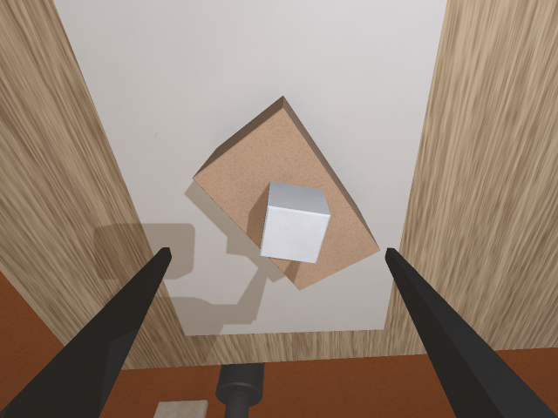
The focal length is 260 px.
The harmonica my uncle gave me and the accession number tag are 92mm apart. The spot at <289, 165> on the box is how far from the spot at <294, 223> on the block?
Approximately 48mm
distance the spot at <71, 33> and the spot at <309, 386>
Approximately 1982mm
